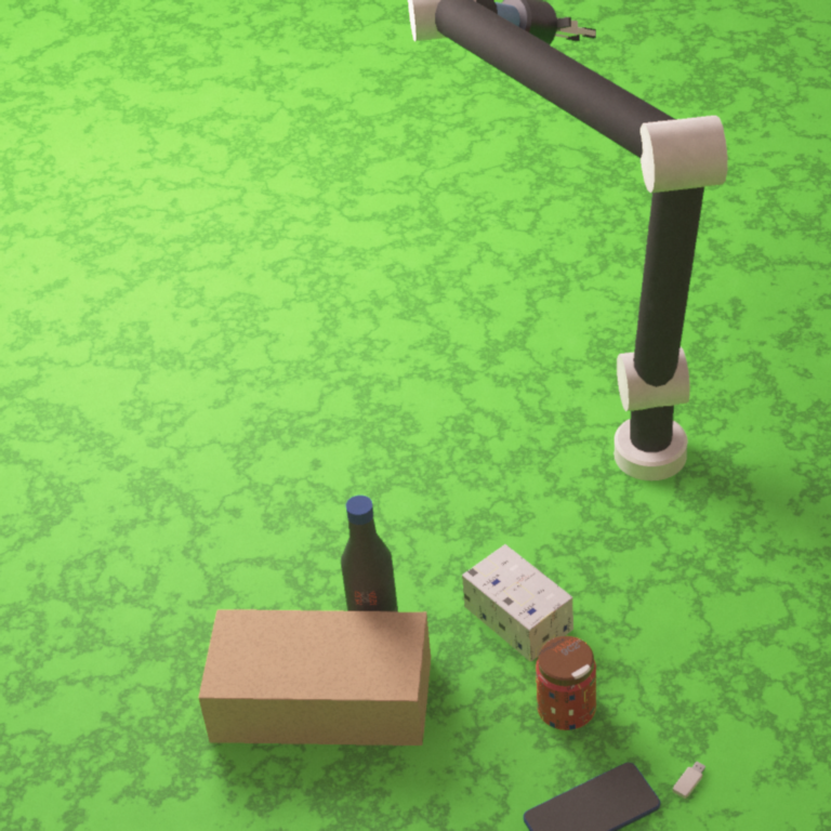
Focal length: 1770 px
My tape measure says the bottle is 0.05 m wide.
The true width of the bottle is 0.05 m.
